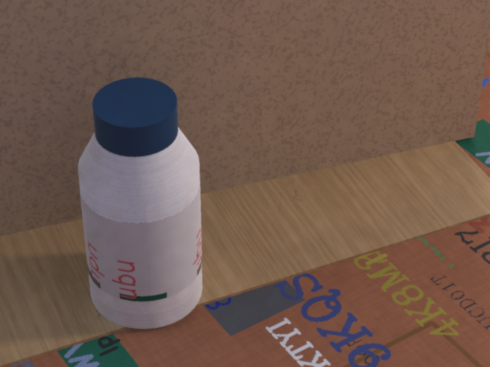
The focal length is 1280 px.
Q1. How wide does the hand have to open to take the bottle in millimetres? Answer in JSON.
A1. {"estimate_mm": 44}

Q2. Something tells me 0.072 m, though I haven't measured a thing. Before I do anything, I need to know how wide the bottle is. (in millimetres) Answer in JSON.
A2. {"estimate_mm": 44}

